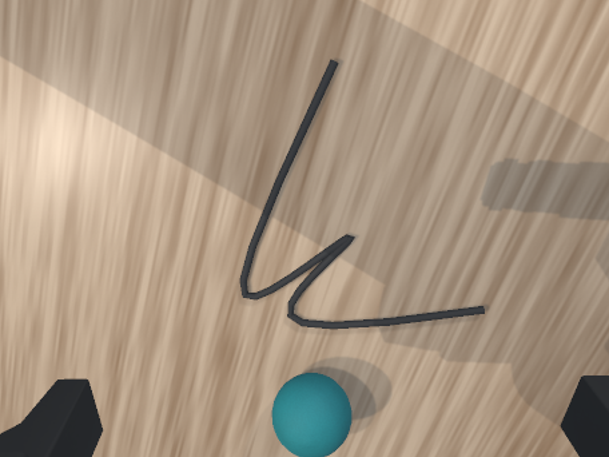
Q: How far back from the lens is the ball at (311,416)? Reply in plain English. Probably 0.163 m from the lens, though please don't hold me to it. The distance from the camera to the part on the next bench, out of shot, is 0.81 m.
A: The depth of the ball at (311,416) is 0.22 m.
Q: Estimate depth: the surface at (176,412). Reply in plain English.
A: The depth at the surface at (176,412) is 0.277 m.
